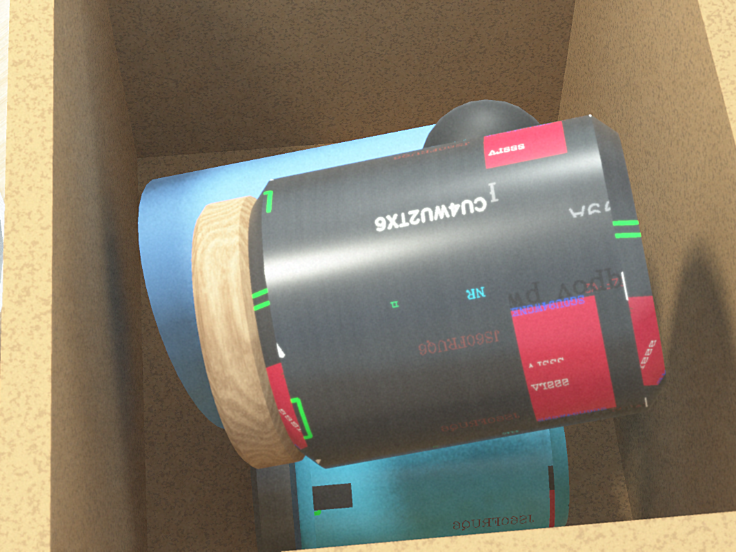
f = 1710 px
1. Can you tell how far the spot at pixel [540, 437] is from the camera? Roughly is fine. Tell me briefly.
57 cm from the camera.
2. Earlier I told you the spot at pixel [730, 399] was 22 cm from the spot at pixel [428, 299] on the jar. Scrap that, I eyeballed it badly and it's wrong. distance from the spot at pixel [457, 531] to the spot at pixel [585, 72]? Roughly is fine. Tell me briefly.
18 cm
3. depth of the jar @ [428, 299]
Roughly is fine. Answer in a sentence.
That's 41 cm.
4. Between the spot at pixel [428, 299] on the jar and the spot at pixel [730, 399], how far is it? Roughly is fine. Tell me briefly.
10 cm
